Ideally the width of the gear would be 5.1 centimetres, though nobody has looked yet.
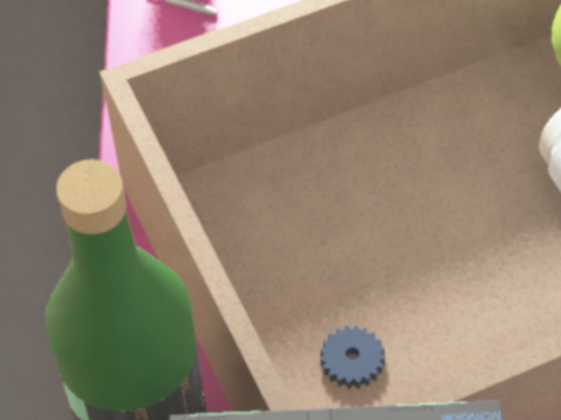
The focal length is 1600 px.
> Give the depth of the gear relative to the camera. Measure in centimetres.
101 cm.
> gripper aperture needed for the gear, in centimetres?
4 cm.
